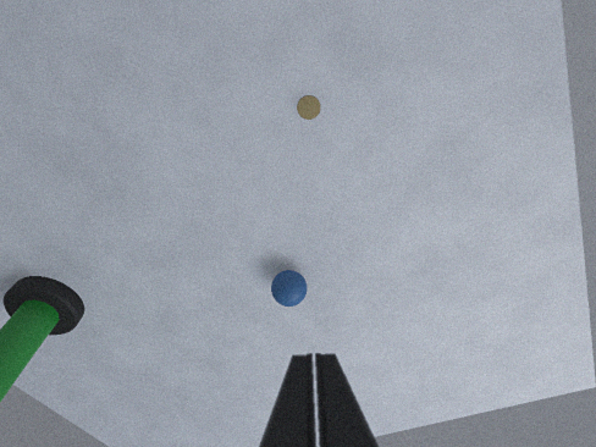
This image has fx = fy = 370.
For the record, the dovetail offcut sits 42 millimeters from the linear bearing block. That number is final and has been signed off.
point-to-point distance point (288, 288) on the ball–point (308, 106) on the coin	197 millimeters
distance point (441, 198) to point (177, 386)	488 millimeters
